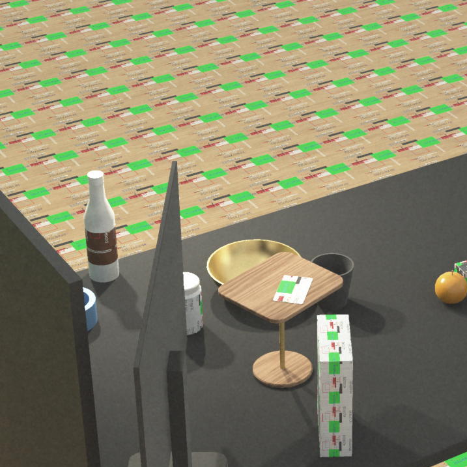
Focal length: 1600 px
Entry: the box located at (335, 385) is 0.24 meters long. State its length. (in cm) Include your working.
Actual size: about 24.0 cm, as given
Answer: 24.0 cm
